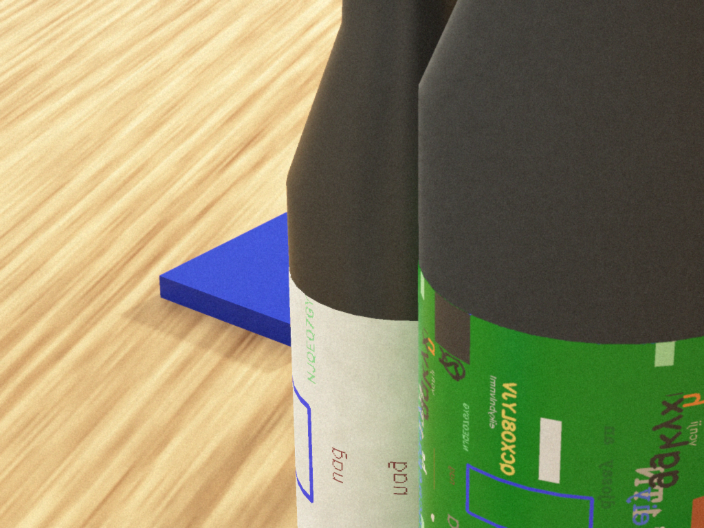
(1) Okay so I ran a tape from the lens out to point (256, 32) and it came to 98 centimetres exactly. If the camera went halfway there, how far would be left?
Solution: 49 centimetres
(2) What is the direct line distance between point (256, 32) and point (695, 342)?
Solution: ~64.7 centimetres
